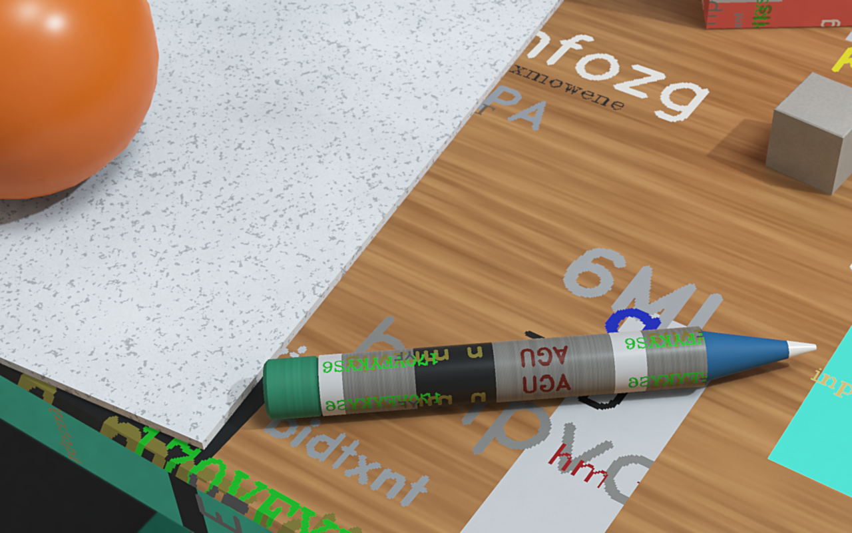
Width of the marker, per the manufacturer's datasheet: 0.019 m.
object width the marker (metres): 0.019
